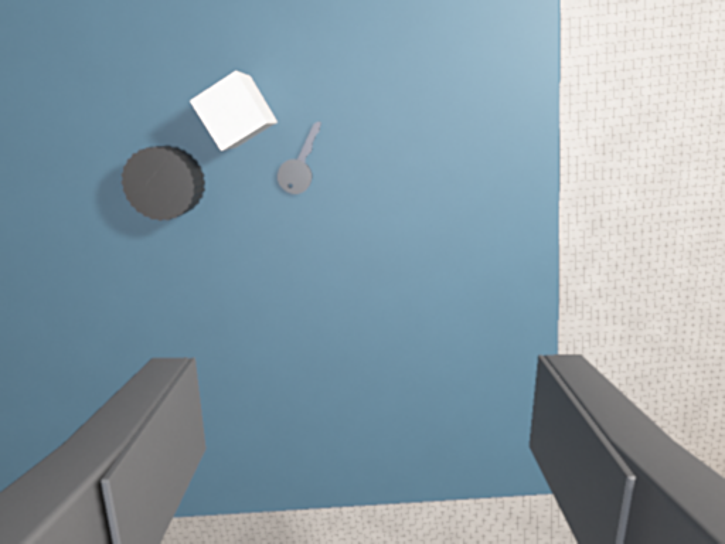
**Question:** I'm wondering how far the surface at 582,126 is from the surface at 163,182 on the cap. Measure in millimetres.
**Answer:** 916mm

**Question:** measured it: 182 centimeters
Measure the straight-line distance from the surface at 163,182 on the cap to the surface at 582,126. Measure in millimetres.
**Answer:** 1820mm

